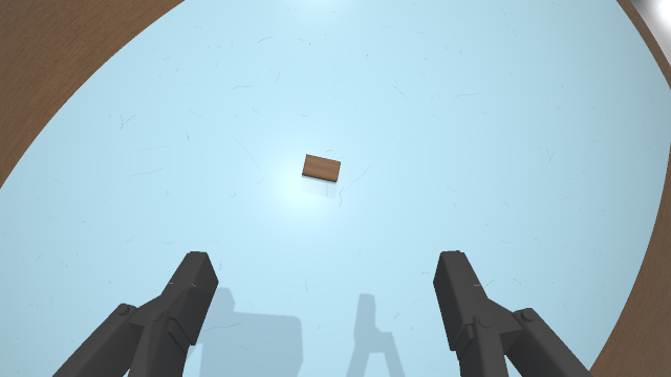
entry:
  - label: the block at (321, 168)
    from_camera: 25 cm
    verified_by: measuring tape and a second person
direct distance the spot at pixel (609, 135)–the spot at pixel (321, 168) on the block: 45.3 cm
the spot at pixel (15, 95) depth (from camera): 90.2 cm
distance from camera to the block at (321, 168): 25 cm
